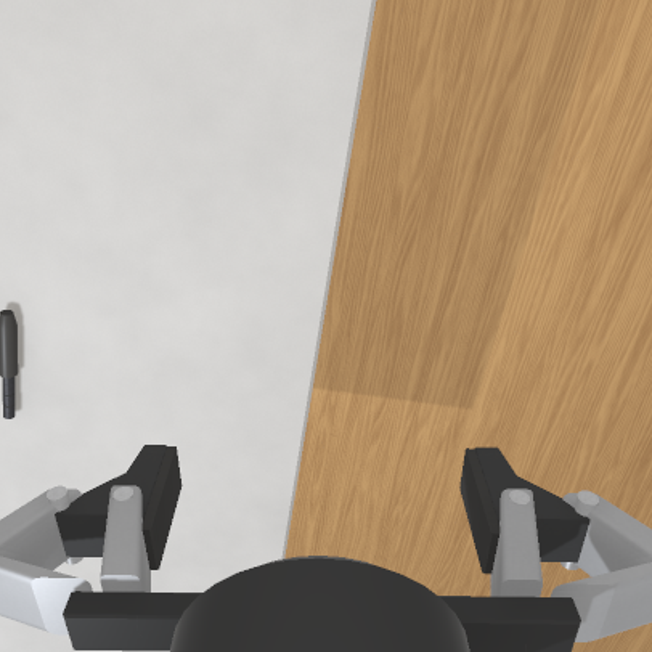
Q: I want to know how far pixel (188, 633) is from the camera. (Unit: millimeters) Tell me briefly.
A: It's 103 millimetres away.
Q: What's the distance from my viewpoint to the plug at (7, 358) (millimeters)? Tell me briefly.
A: The plug at (7, 358) sits about 330 millimetres away.
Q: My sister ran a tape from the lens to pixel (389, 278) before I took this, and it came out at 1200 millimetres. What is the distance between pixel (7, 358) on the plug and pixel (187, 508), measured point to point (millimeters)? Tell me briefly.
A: I get 144 millimetres.
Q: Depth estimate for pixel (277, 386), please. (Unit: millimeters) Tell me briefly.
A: The depth is 359 millimetres.
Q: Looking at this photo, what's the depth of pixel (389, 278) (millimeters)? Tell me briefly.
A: 1200 millimetres from the camera.
